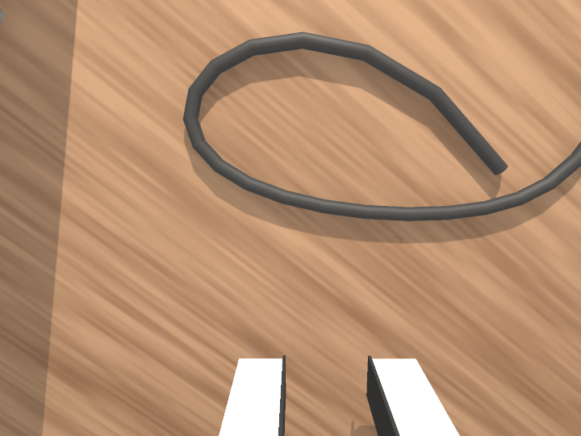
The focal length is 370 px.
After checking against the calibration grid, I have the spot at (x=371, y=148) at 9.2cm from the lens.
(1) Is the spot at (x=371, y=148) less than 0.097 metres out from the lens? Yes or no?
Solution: Yes
